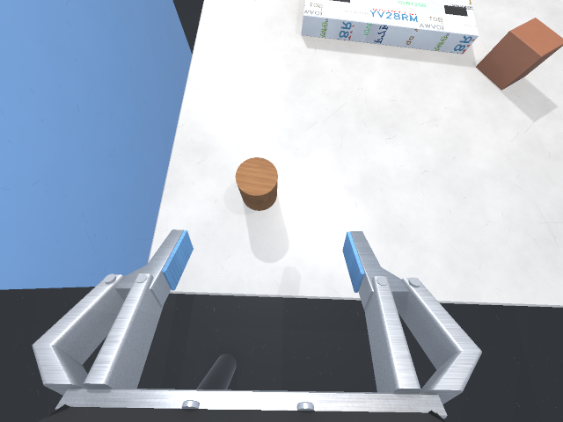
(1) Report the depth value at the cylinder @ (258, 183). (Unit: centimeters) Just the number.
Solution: 19.4
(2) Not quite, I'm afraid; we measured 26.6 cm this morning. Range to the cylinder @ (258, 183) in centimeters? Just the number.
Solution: 26.6
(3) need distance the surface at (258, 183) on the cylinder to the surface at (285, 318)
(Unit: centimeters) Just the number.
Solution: 134.6
